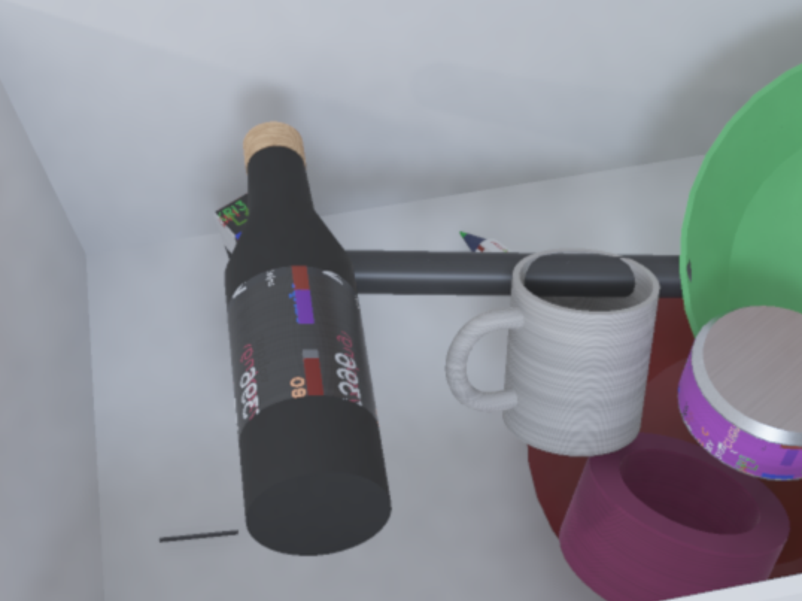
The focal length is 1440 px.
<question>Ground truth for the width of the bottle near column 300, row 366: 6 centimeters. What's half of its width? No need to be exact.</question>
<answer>3 centimeters.</answer>
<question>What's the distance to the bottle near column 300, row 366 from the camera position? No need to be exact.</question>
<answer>64 centimeters.</answer>
